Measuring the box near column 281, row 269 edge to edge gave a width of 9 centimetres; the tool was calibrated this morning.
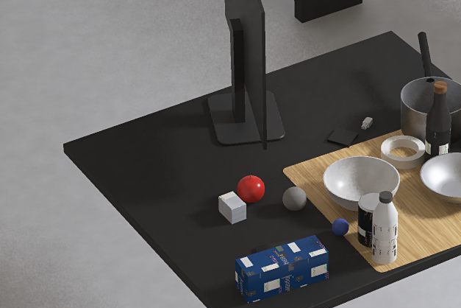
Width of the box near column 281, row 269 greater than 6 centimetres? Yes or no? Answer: yes
